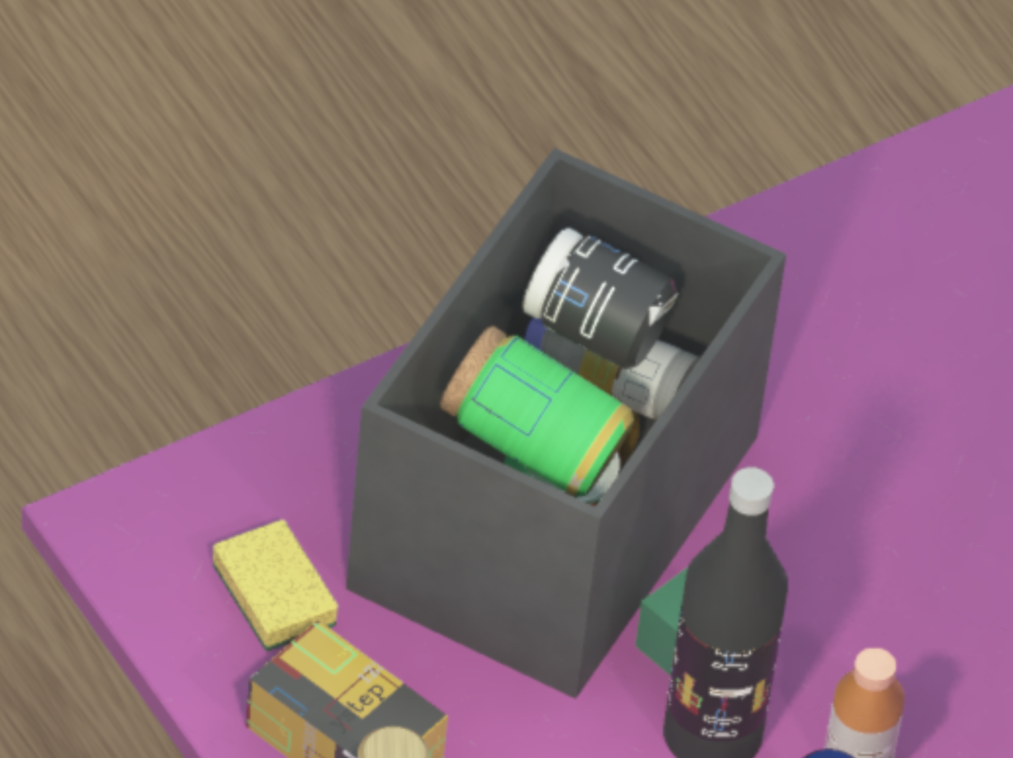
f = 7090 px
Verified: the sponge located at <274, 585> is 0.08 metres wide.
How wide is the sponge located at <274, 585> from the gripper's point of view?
0.08 metres wide.
